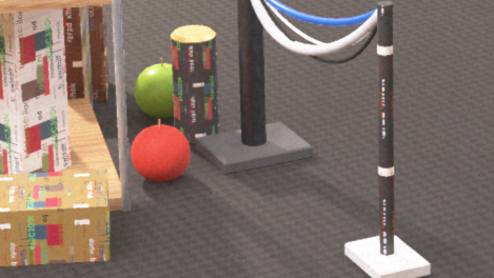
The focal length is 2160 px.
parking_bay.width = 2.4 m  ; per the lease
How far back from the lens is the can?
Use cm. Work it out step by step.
True span ≈ 13.2 cm
Endpoints: (192, 25), (197, 137)
Apparent span = sqrt((197 - 192)^2 + (137 - 25)^2) = 112 px
Distance = focal length * true span / apparent span = 2160 * 13.2 / 112 = 254.6 cm
